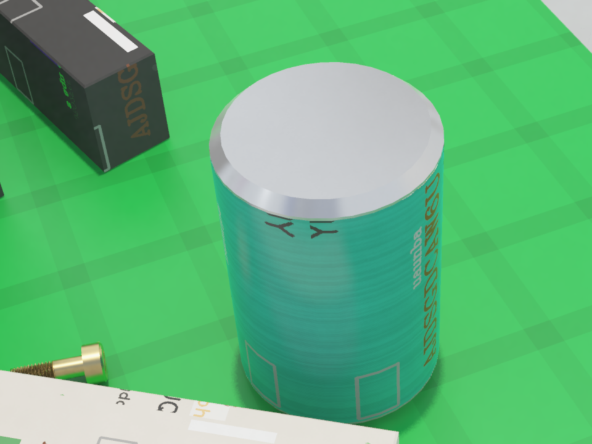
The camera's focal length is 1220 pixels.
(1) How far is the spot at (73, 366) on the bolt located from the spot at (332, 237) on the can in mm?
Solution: 134 millimeters
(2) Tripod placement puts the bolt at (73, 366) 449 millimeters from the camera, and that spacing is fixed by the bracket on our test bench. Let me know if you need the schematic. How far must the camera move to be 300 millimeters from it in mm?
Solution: 149 millimeters
